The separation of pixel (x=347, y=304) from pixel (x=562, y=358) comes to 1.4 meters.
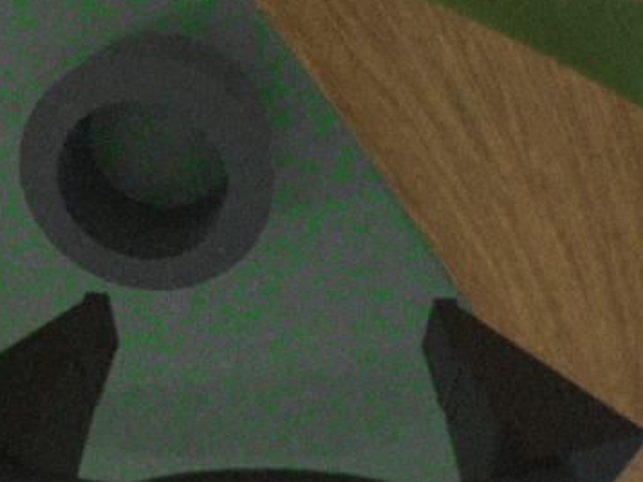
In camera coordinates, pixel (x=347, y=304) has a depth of 0.237 meters.
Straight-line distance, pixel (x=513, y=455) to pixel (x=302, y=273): 0.17 meters.
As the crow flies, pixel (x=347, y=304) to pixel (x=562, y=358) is 1.4 meters.
